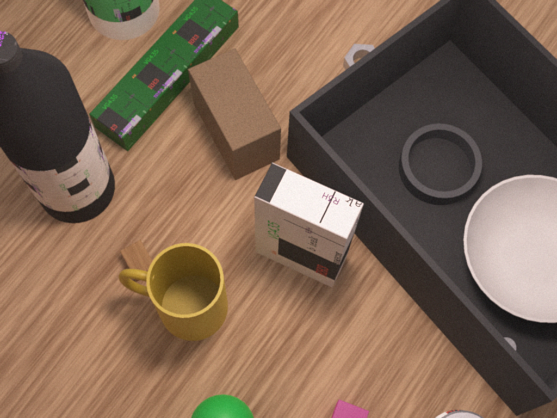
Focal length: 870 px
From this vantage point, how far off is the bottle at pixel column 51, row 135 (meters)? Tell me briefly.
Approximately 0.774 m.
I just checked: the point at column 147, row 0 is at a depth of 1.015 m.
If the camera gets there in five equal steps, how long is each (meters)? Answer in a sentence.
Going by the figure you gave, it's 0.203 m.
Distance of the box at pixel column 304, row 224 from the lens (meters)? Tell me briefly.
Depth: 0.811 m.
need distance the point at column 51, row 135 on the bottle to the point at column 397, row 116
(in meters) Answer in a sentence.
I get 0.429 m.
